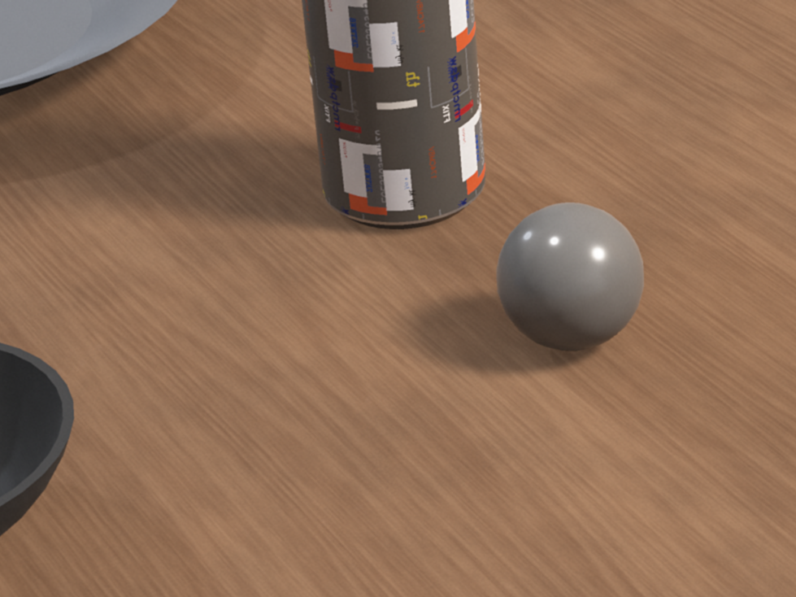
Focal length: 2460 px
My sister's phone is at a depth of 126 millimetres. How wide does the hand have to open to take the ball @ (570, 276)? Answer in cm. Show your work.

Distance ~ 70.2 cm
Edges: (517, 329), (622, 224)
Span in the image = sqrt((622 - 517)**2 + (329 - 224)**2) = 148 px
Actual span = distance * span in the image / focal length = 70.2 * 148 / 2460 = 4.2 cm
